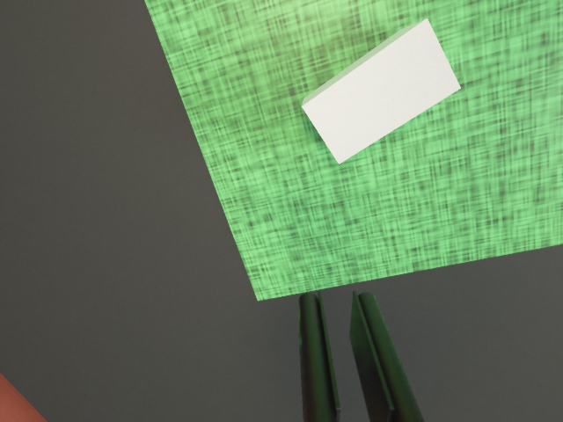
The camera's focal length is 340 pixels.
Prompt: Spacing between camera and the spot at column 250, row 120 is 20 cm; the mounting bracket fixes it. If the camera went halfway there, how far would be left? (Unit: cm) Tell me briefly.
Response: Going by the figure you gave, it's 10 cm.

